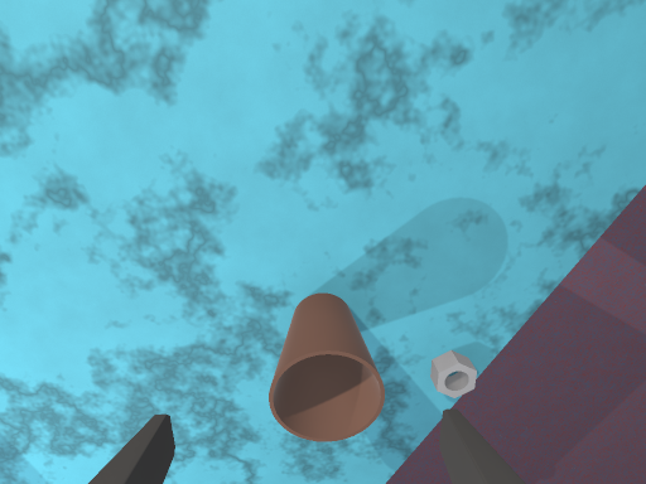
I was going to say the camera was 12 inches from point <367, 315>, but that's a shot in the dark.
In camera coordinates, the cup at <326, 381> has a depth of 11.8 inches.
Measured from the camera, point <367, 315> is 13.3 inches away.
